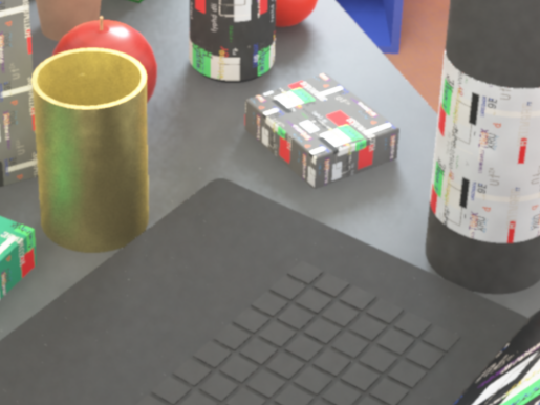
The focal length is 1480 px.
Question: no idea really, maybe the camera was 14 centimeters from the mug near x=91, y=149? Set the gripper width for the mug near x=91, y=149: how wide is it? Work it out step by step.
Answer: Distance from the camera ≈ 94.0 cm
Opposite edges: (37, 151), (147, 149)
Span in the image = sqrt((147 - 37)^2 + (151 - 149)^2) = 110 px
True span = distance from the camera * span in the image / focal length = 94.0 * 110 / 1480 = 7.0 cm
